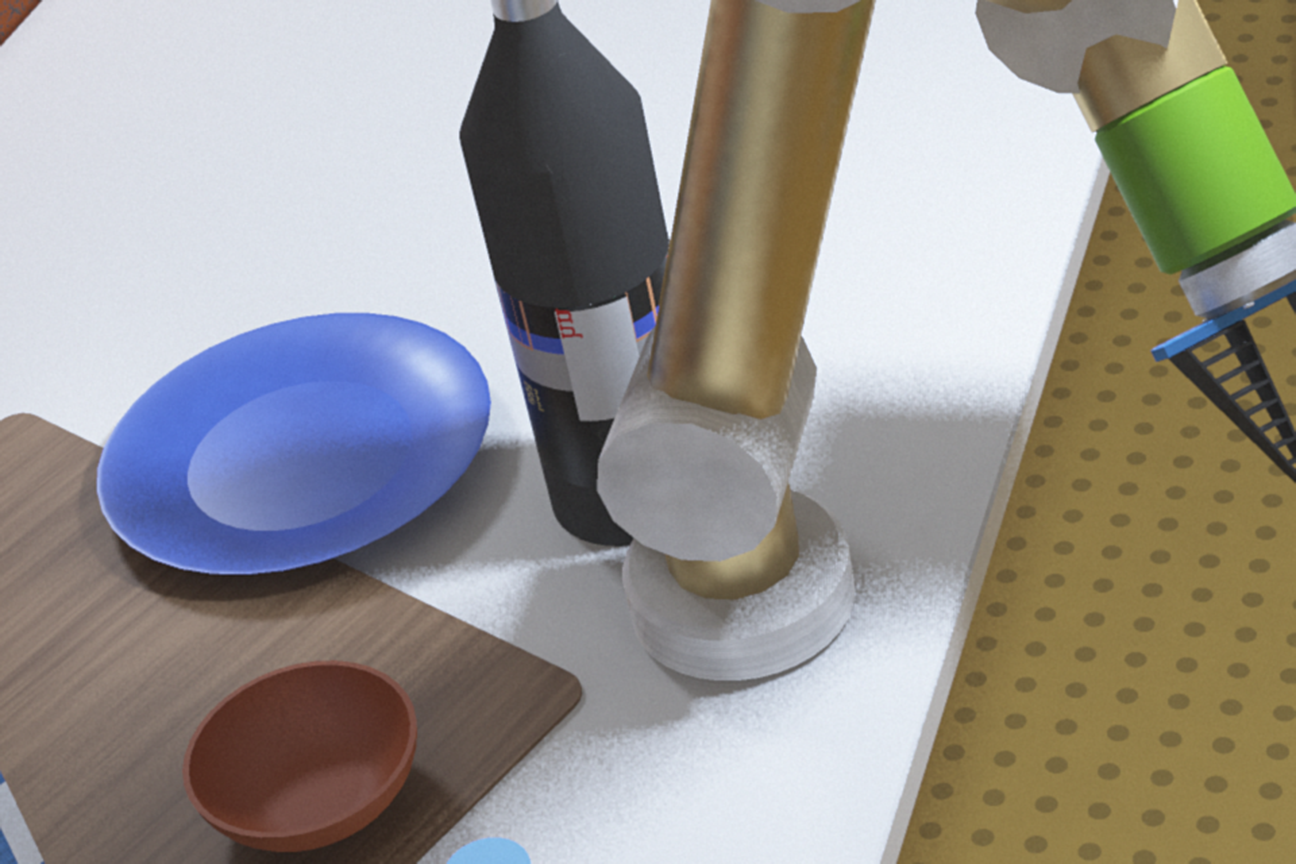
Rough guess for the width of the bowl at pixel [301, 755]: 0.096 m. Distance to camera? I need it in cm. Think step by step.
True size ~ 10.9 cm
Opposite edges: (197, 809), (411, 702)
Size in pixels = sqrt((411 - 197)**2 + (809 - 702)**2) = 239 px
Focal length ~ 2530 px
Distance from the camera = focal length * true size / size in pixels = 2530 * 10.9 / 239 = 115.4 cm
